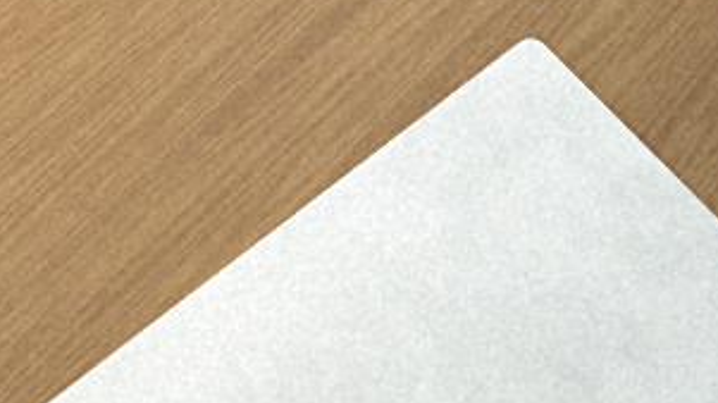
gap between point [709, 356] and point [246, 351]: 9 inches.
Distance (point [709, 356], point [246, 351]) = 9 inches
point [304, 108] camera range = 17 inches
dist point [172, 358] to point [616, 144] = 10 inches
